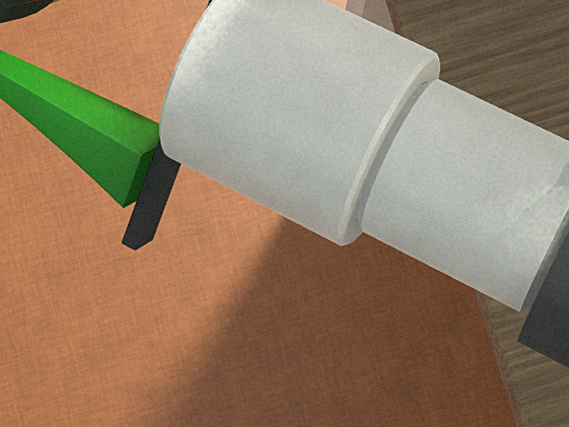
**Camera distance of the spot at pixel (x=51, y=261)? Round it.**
About 147 centimeters.

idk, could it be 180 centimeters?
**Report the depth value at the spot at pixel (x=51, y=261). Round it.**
Somewhere near 147 centimeters.

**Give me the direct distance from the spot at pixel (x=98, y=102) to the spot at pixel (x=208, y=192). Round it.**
Close to 102 centimeters.

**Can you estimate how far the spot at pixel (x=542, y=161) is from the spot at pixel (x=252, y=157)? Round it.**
Around 8 centimeters.

